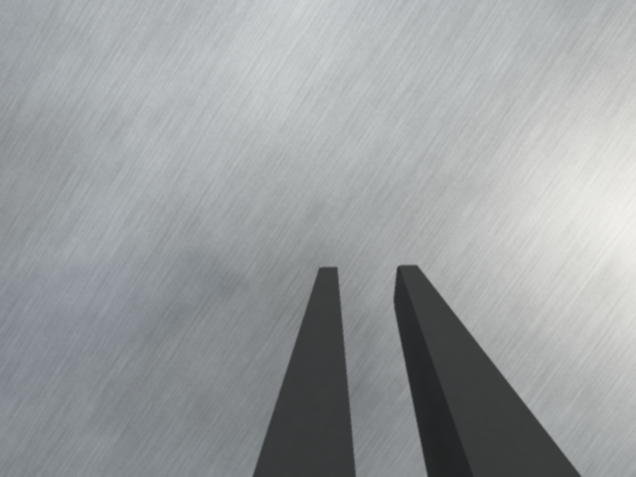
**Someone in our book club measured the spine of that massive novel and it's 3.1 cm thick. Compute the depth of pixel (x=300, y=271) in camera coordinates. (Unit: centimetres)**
~11.8 cm

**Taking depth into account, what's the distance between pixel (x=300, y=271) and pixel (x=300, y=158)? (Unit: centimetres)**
~3.4 cm

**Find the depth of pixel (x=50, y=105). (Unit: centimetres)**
~11.1 cm

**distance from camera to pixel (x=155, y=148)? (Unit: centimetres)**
~11.3 cm

